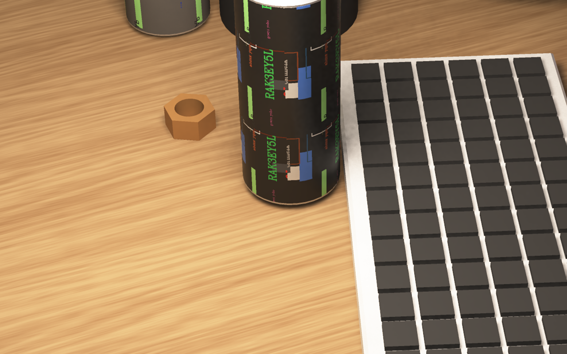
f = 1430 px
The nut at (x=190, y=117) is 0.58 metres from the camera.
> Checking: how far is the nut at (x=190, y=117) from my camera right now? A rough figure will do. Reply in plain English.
The depth is 0.58 metres.
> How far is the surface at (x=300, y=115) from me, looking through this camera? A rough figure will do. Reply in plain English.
The depth is 0.52 metres.
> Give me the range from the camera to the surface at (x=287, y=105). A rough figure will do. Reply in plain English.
The depth is 0.52 metres.
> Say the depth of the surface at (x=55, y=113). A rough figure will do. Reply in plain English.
0.6 metres from the camera.
